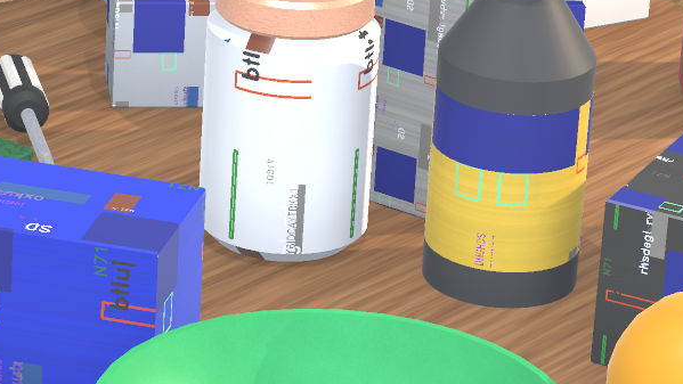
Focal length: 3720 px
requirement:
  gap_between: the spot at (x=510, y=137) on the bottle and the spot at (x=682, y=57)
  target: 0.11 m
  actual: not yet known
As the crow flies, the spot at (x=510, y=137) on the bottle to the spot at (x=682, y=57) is 0.25 m.
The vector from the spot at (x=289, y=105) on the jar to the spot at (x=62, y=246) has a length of 0.16 m.
